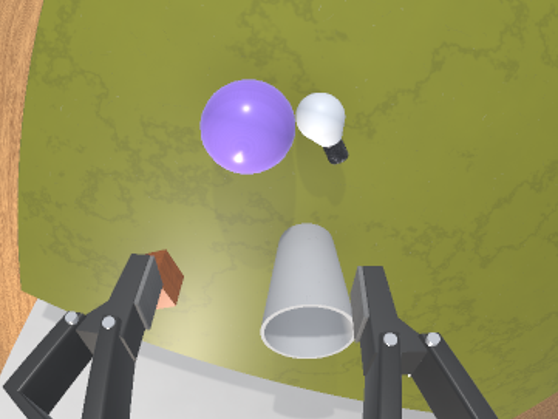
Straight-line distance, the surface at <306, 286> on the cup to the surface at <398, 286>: 172 millimeters.
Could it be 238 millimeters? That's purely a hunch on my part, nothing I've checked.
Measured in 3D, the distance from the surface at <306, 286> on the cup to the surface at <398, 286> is 172 millimeters.
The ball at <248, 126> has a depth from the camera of 228 millimeters.
